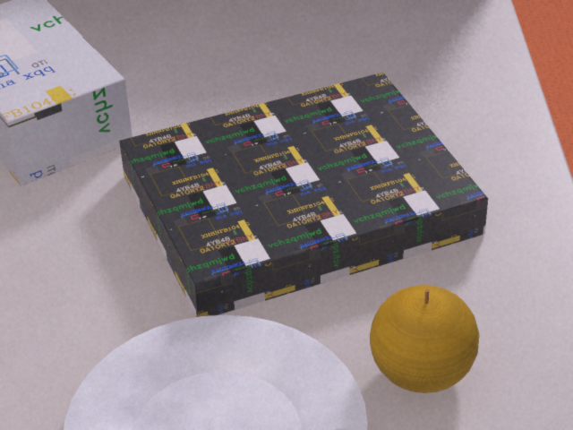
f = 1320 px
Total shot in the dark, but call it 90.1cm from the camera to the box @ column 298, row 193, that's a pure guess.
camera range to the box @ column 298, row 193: 95.2cm.
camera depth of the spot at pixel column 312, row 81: 112.2cm.
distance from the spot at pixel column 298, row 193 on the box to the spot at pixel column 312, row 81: 19.6cm.
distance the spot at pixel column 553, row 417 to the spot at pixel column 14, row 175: 45.2cm.
